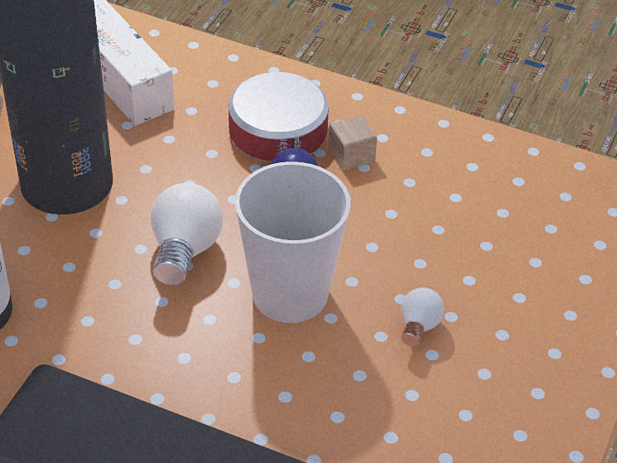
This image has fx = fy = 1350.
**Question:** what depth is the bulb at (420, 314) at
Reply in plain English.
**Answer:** Estimated at 39.1 in.

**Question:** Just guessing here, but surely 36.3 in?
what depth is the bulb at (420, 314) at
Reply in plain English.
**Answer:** 39.1 in or so.

